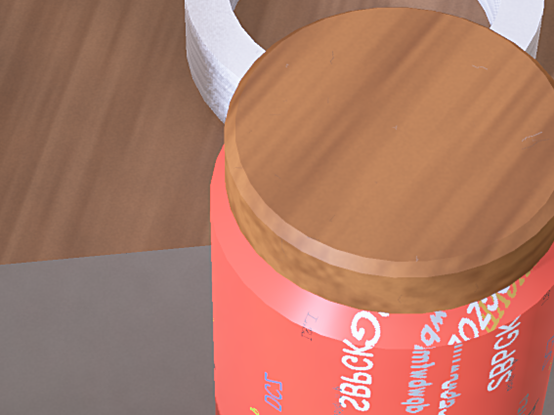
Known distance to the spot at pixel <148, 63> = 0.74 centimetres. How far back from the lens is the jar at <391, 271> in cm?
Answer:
approximately 36.4 centimetres
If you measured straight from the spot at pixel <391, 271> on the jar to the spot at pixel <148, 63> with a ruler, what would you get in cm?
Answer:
approximately 23.7 centimetres
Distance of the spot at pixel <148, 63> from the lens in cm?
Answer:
That 0.74 centimetres doesn't fit this picture. I'd estimate 58.9 centimetres.
